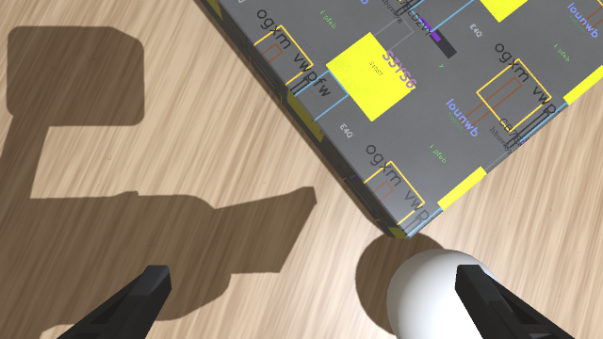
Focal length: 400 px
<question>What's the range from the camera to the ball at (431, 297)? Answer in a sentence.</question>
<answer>Along the camera's viewing axis, the ball at (431, 297) is 17.6 centimetres out.</answer>
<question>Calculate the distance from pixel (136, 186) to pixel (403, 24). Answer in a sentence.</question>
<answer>From pixel (136, 186) to pixel (403, 24) it is 16.8 centimetres.</answer>
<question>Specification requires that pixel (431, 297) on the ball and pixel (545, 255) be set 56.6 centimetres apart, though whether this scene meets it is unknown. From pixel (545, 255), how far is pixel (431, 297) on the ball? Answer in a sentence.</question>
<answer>The straight-line distance between pixel (431, 297) on the ball and pixel (545, 255) is 10.2 centimetres.</answer>
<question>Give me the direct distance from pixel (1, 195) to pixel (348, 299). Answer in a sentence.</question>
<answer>The vector from pixel (1, 195) to pixel (348, 299) has a length of 19.9 centimetres.</answer>
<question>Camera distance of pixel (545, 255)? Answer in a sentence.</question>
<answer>Pixel (545, 255) sits 23.3 centimetres from the camera.</answer>
